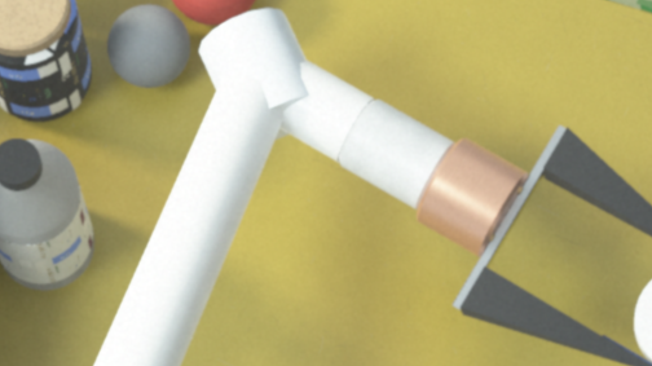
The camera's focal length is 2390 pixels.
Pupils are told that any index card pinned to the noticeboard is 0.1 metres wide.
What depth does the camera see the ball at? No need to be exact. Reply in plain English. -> The depth at the ball is 1.6 metres.
